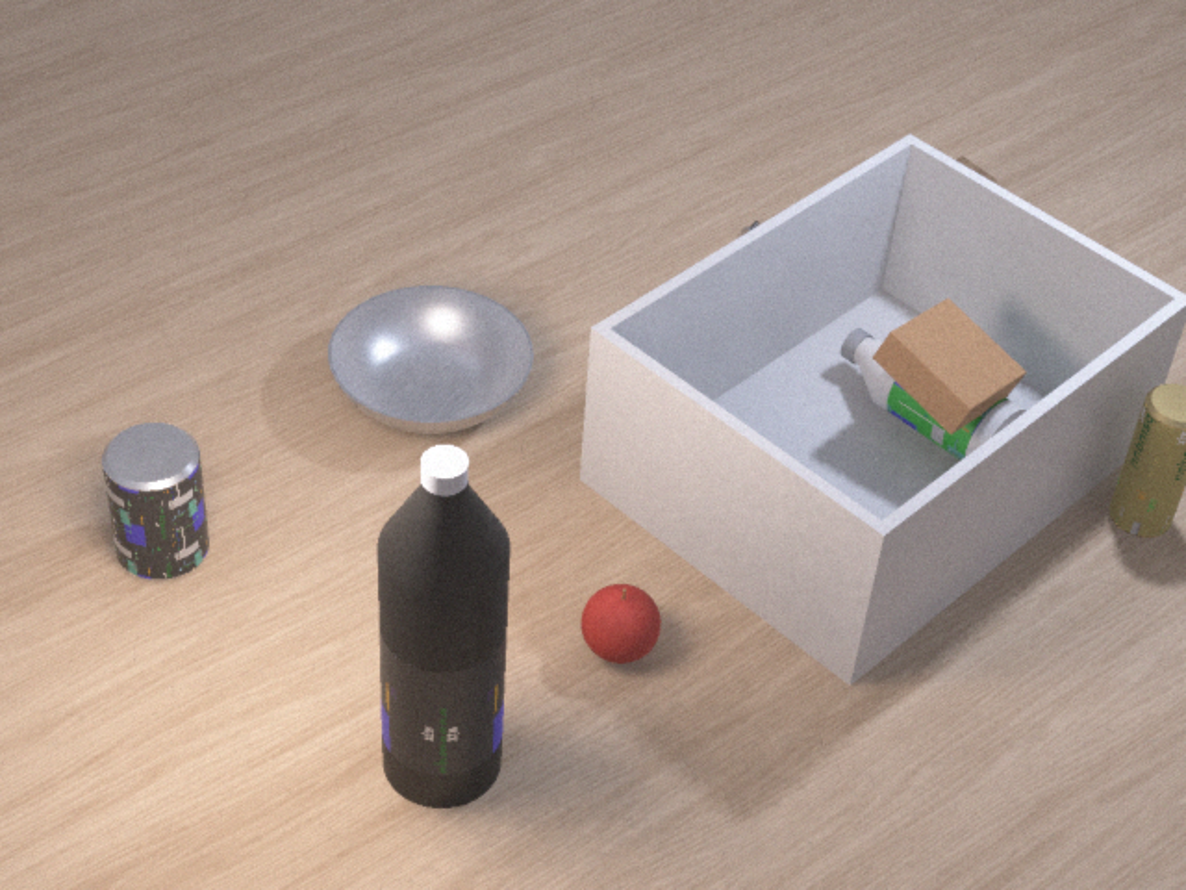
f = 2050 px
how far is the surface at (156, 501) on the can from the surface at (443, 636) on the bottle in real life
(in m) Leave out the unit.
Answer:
0.32
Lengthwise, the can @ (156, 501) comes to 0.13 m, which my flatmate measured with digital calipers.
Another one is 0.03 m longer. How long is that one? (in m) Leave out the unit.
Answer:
0.16
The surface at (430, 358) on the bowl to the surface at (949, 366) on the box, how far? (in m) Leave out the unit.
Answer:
0.47
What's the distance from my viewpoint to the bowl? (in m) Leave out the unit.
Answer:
1.89
